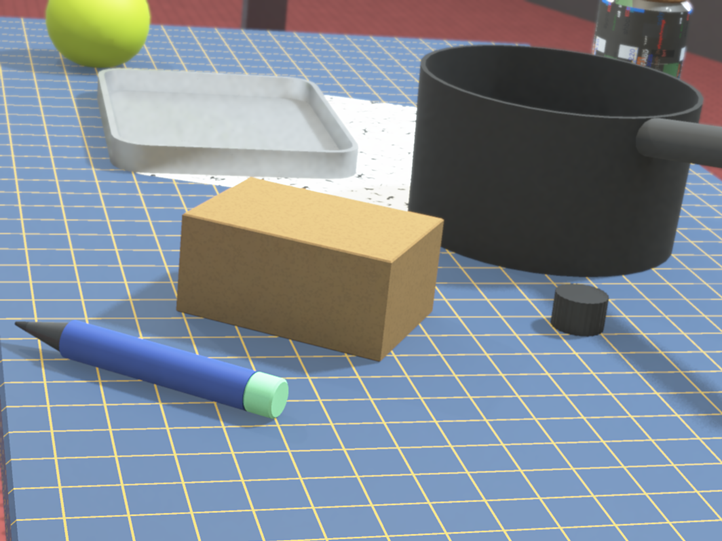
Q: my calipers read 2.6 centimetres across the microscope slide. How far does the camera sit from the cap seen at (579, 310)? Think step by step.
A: Real span ≈ 2.8 cm
Endpoints: (553, 306), (606, 314)
Span in pixels = √((606 - 553)² + (314 - 306)²) = 54 px
Focal length ≈ 1570 px
Distance from the camera = focal length · real span / span in pixels = 1570 · 2.8 / 54 = 81.4 cm
